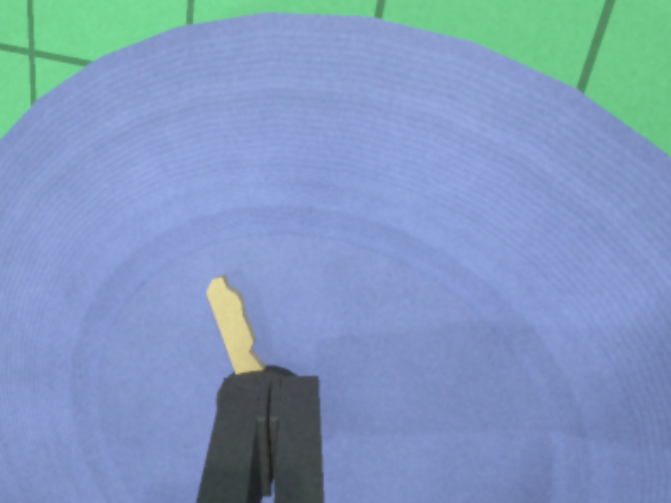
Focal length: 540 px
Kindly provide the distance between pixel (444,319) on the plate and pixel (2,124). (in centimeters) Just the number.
12.8
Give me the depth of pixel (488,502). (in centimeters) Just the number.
14.2
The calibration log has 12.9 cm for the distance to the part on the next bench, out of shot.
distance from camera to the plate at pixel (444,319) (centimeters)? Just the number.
12.8
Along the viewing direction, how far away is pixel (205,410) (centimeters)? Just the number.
15.4
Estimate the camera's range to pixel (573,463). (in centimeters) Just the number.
13.1
